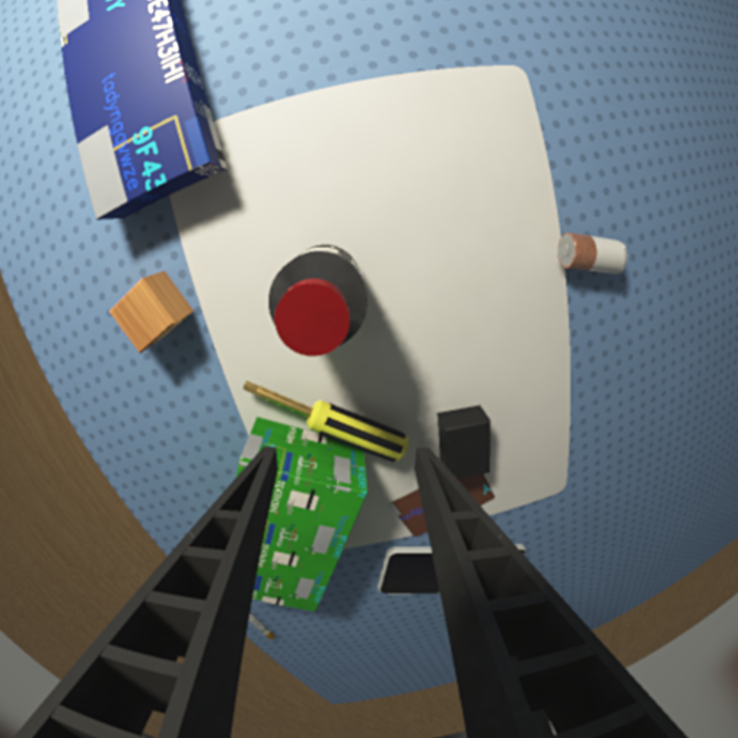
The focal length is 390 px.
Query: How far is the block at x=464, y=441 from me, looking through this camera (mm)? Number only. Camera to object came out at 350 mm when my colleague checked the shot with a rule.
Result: 350
